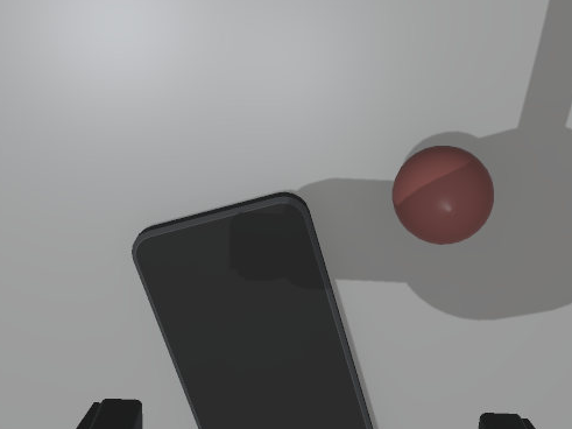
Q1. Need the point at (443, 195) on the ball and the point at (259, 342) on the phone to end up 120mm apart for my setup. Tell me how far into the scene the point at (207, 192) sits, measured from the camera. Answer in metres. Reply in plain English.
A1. About 0.255 meters from the camera.

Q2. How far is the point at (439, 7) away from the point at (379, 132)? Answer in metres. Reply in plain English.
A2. Around 0.046 meters.

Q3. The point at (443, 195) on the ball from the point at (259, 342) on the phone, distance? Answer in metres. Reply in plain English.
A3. That's roughly 0.094 meters.

